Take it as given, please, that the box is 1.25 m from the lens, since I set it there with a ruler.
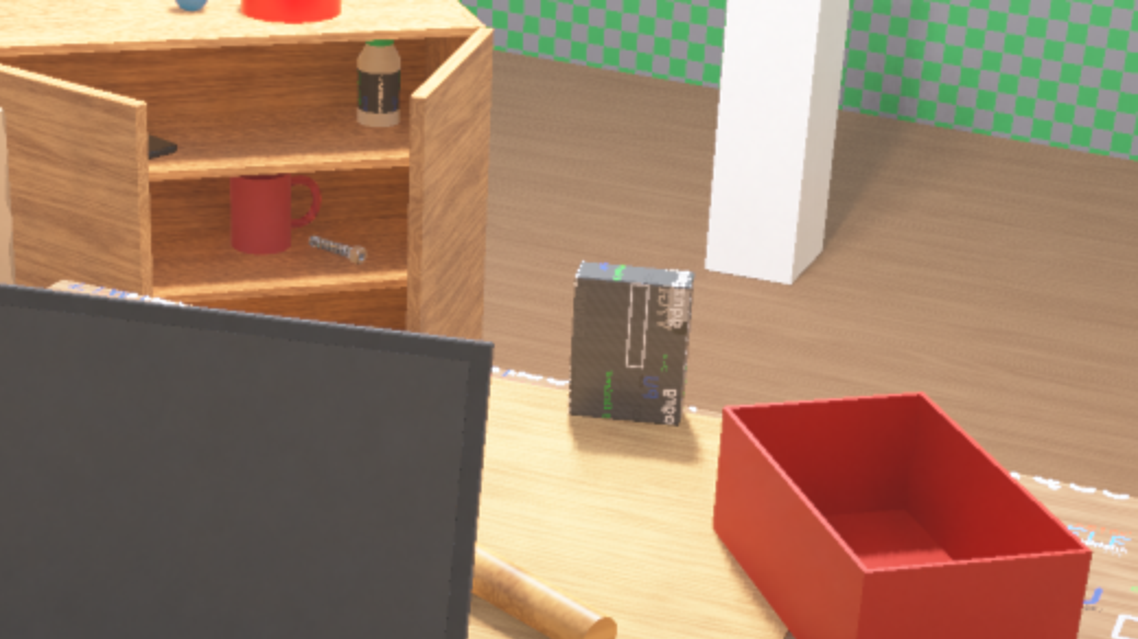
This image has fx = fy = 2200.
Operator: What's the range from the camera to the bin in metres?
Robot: 1.17 m
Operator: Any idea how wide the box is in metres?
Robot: 0.07 m
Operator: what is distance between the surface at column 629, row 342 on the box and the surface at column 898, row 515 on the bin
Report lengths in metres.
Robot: 0.19 m
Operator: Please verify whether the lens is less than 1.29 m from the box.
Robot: Yes
